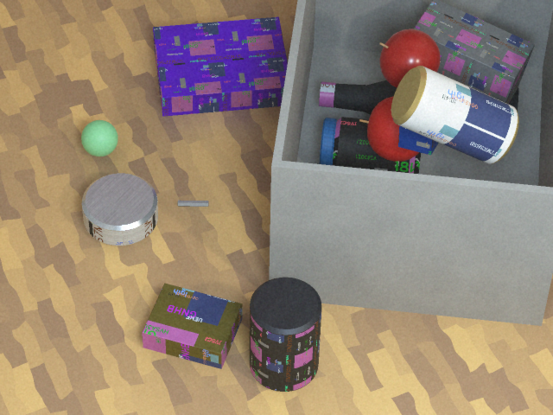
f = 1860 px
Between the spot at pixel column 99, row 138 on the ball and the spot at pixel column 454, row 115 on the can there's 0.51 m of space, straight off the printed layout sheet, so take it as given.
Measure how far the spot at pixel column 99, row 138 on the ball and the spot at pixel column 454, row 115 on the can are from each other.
It's 0.51 m, as stated.
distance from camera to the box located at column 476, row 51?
2.37 m.
